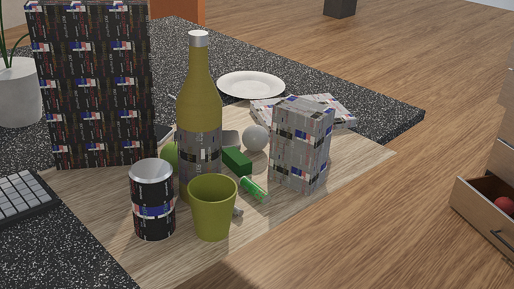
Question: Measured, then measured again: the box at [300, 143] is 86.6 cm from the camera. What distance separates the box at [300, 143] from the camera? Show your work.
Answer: Distance ≈ 86.6 cm (from the question)
There's nothing to calculate: the depth is 86.6 cm.
